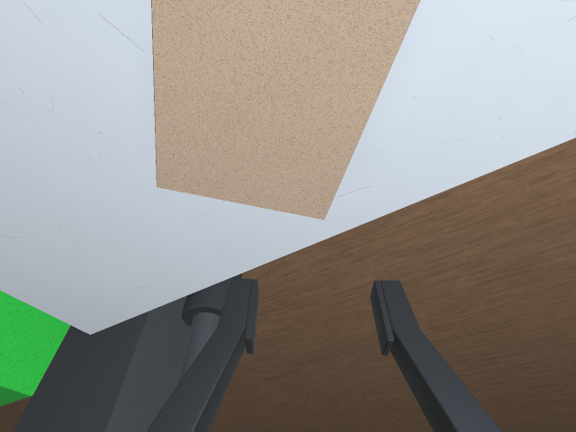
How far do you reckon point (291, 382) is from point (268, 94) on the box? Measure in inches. 95.4
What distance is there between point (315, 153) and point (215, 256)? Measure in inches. 9.8
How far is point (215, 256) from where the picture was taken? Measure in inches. 19.2
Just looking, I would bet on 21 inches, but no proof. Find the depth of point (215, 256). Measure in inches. 19.2
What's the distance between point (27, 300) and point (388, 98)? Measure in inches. 25.7
